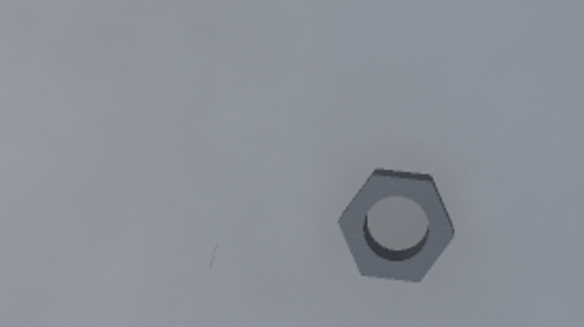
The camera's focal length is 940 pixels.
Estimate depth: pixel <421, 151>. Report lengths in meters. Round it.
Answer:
0.31 m
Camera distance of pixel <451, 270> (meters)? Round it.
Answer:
0.31 m
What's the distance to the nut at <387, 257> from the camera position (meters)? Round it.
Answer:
0.3 m
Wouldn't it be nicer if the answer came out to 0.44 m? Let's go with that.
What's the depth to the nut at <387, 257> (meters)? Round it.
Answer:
0.3 m
